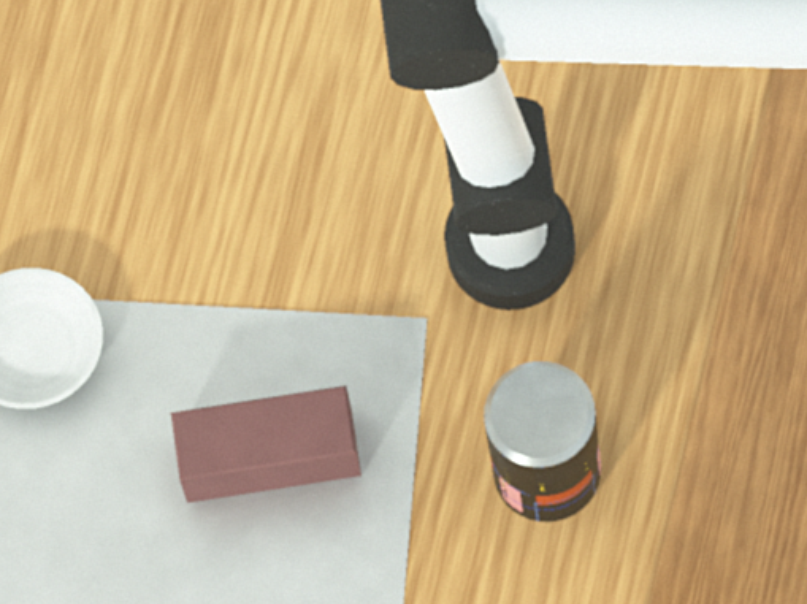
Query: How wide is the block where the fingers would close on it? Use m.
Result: 0.06
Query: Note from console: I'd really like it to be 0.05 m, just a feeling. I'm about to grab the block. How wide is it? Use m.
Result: 0.06
